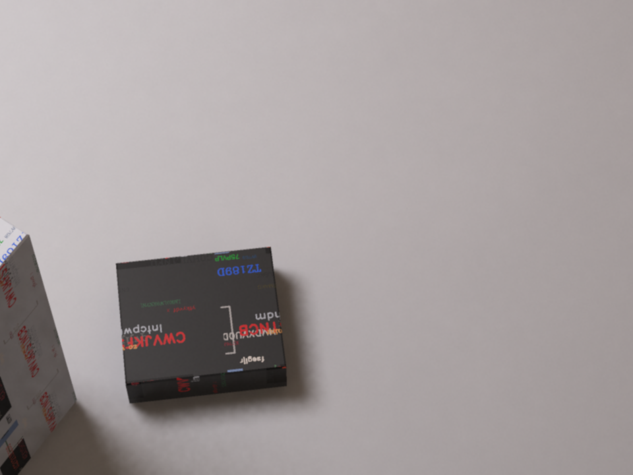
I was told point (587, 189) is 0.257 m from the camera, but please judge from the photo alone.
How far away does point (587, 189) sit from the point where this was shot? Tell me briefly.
It's roughly 0.907 m from the lens.
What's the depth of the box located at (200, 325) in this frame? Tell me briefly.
I'd estimate 0.842 m.
